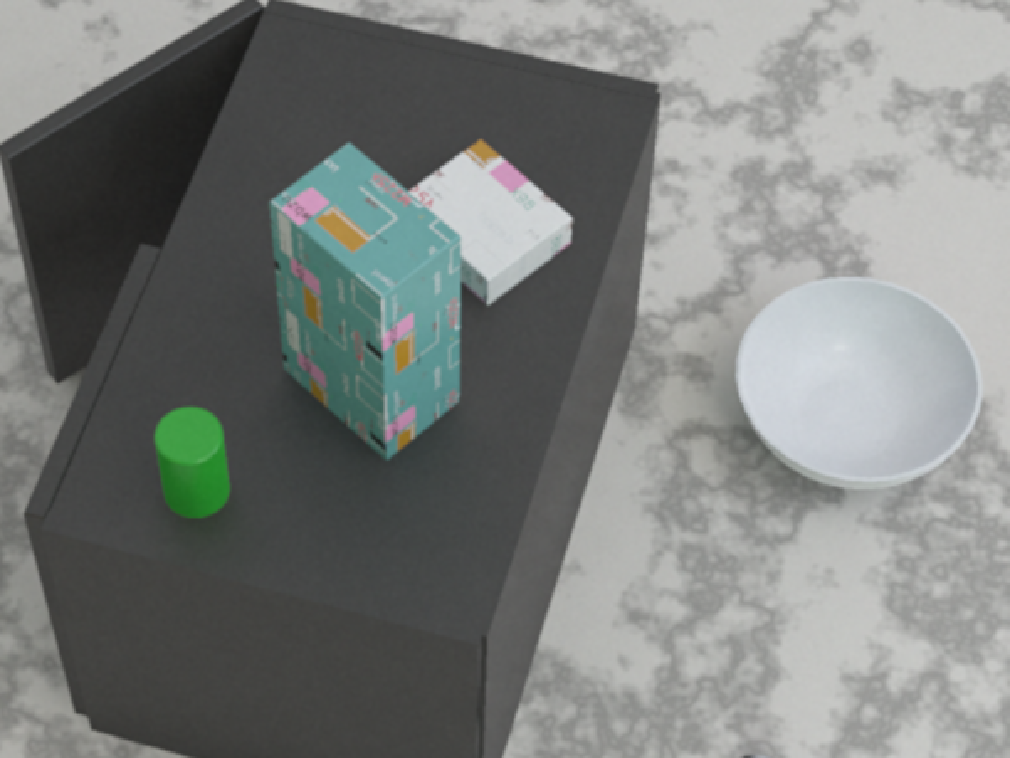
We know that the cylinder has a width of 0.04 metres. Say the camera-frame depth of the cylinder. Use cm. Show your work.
True span: about 4.0 cm (as stated)
Opposite edges: (161, 467), (224, 457)
Span in pixels = sqrt((224 - 161)^2 + (467 - 457)^2) = 64 px
Focal length: about 2690 px
Distance = focal length * true span / span in pixels = 2690 * 4.0 / 64 = 168.1 cm
